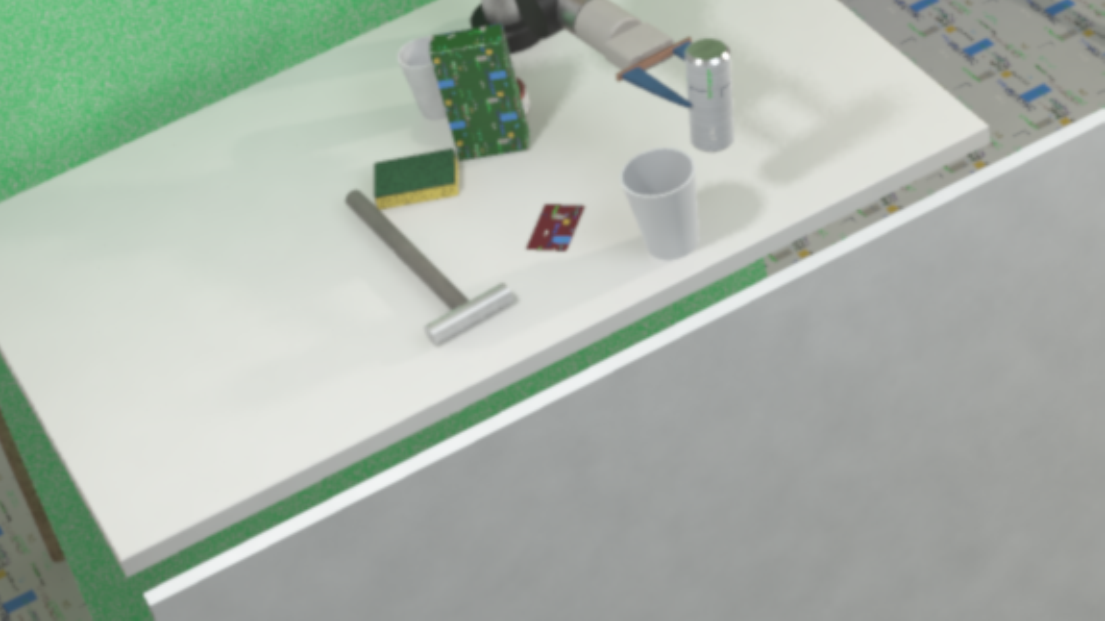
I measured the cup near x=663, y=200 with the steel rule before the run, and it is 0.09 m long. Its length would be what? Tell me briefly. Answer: 0.09 m.
